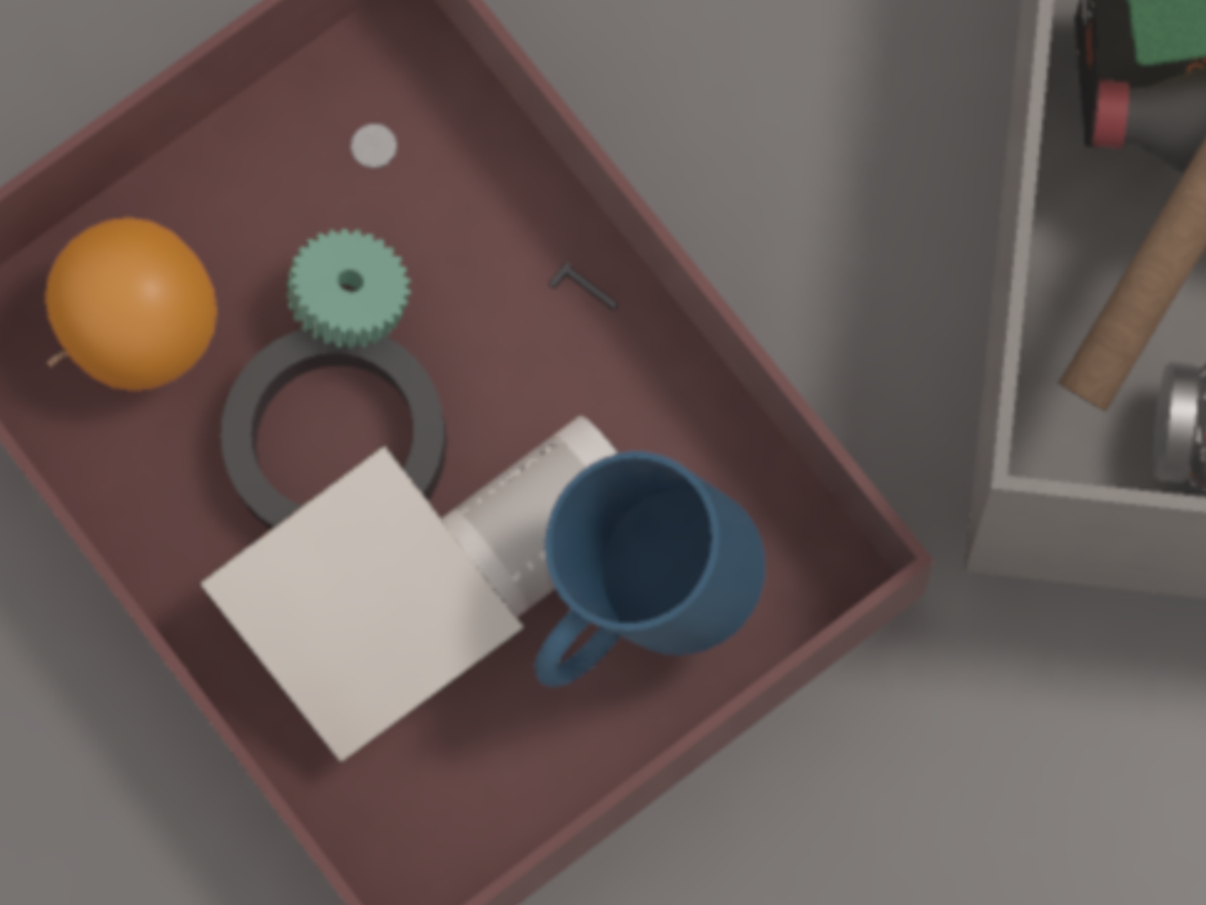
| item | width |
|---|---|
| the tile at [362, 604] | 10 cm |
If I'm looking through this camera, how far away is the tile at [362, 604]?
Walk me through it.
Physical span ≈ 10.0 cm (from the question)
Edge pixels: (273, 671), (452, 537)
Span in pixels = sqrt((452 - 273)^2 + (671 - 537)^2) = 224 px
Focal length ≈ 3780 px
Depth = focal length * physical span / span in pixels = 3780 * 10.0 / 224 = 168.8 cm
